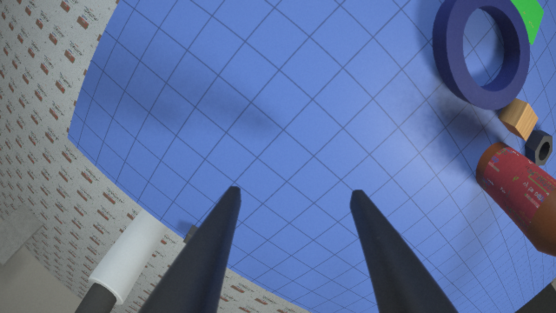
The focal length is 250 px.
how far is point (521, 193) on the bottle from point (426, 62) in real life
~145 mm
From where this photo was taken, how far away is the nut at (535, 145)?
Maybe 173 mm.
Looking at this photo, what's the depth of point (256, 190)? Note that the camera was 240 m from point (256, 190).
That 240 m doesn't fit this picture. I'd estimate 242 mm.
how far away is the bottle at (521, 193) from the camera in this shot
About 139 mm from the camera.
